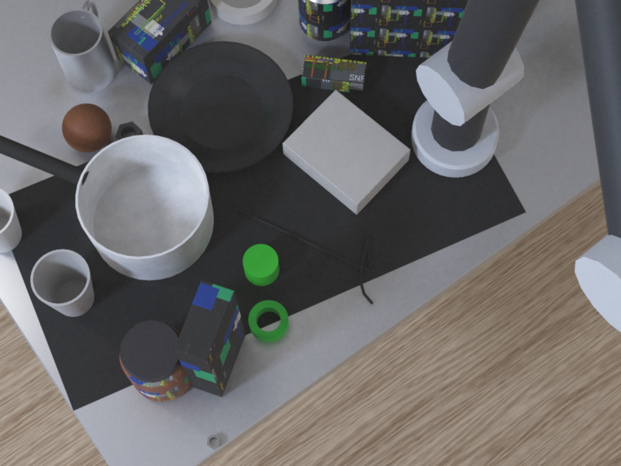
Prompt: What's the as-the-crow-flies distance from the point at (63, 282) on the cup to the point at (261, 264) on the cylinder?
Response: around 26cm

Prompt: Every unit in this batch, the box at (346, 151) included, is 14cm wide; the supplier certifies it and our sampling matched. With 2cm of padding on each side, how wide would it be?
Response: 18cm

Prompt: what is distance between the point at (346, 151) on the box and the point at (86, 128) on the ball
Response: around 35cm

